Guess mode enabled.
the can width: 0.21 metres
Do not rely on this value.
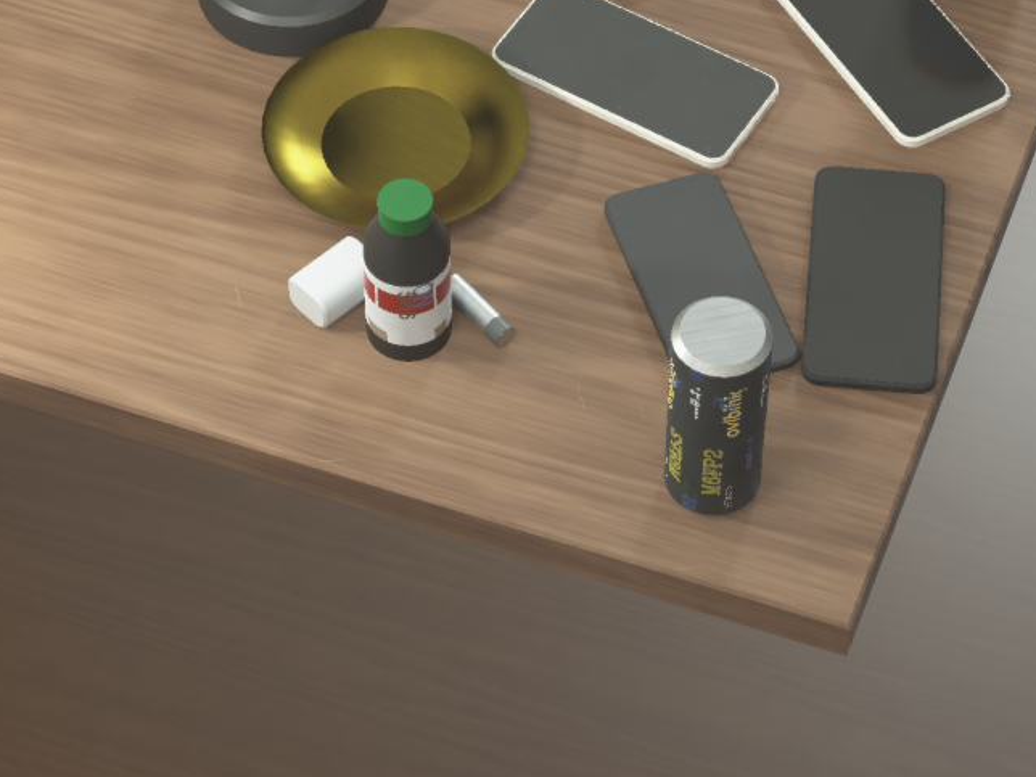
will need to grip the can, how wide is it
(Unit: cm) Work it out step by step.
Depth: about 210.1 cm
Edge pixels: (668, 403), (766, 409)
Size in the image = sqrt((766 - 668)^2 + (409 - 403)^2) = 98 px
Focal length: about 3990 px
Physical size = depth * size in the image / focal length = 210.1 * 98 / 3990 = 5.2 cm
